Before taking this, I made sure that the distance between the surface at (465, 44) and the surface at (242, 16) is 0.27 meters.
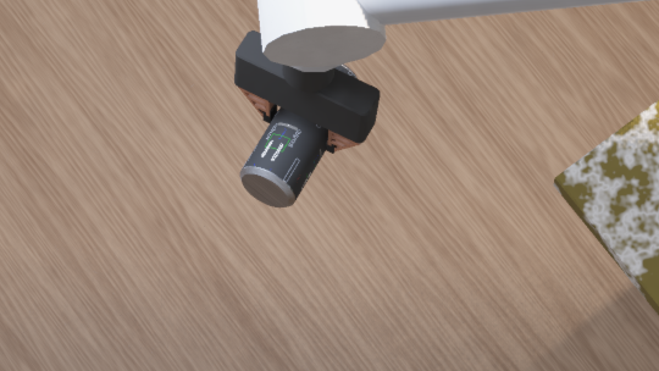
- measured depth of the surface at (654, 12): 2.36 meters
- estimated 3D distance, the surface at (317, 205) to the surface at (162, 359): 0.25 meters
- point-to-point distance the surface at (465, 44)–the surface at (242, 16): 0.27 meters
